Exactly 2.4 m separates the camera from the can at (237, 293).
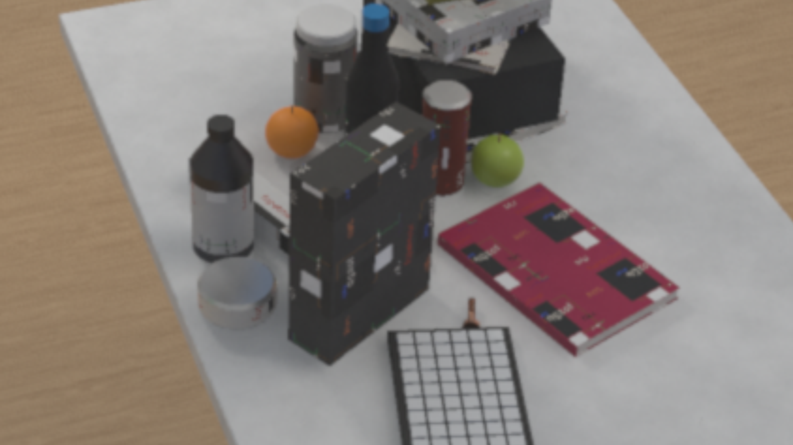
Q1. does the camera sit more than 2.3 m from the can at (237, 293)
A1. Yes.

